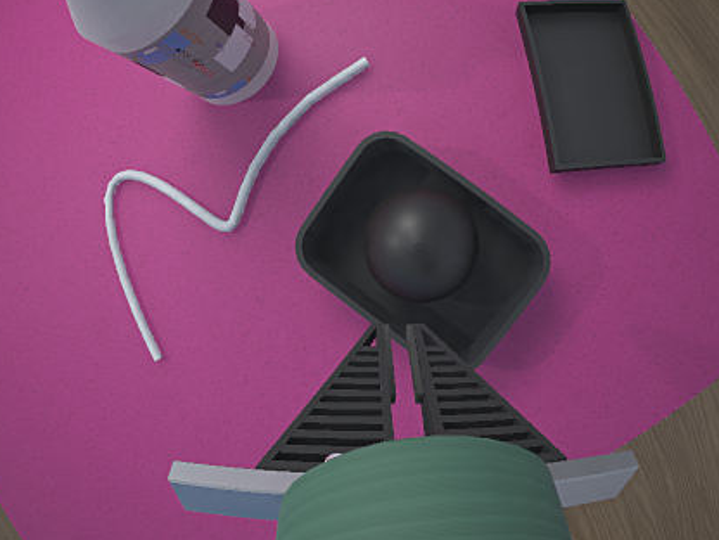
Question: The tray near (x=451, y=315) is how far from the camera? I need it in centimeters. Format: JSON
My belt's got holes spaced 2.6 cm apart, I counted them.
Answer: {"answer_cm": 23.9}

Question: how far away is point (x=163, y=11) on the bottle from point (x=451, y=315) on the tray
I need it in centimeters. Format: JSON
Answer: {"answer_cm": 20.9}

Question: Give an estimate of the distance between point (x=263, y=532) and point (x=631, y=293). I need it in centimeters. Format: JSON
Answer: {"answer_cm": 29.6}

